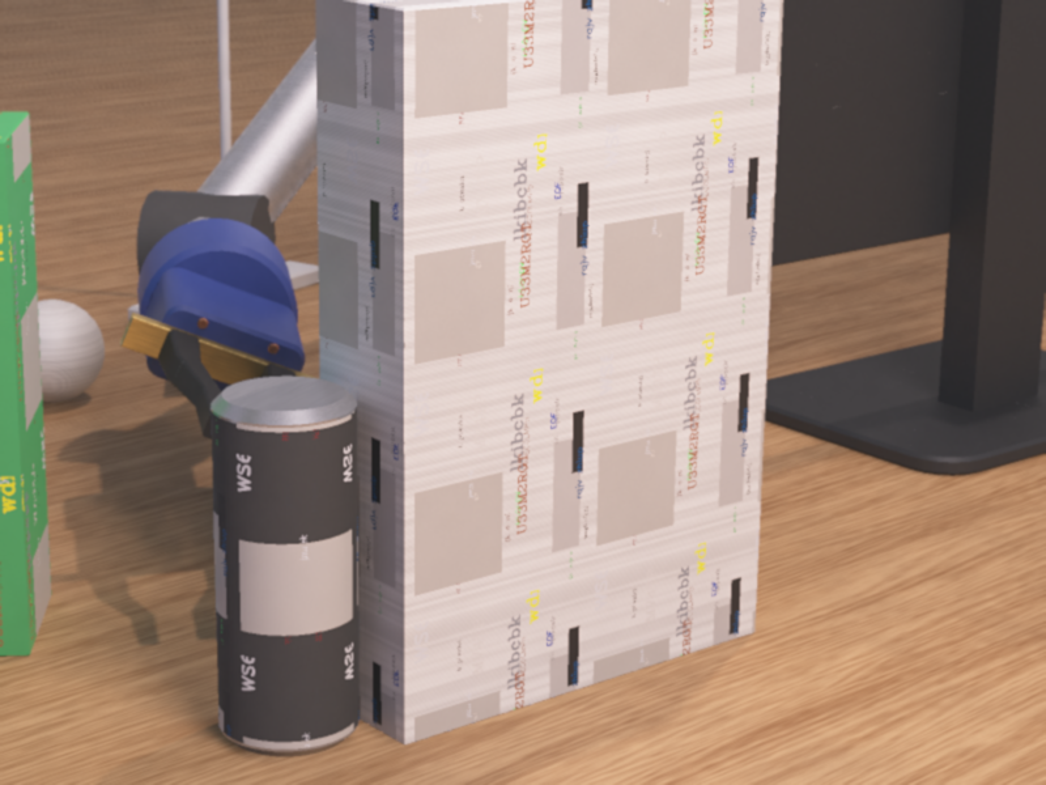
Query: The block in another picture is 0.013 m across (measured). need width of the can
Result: around 0.052 m
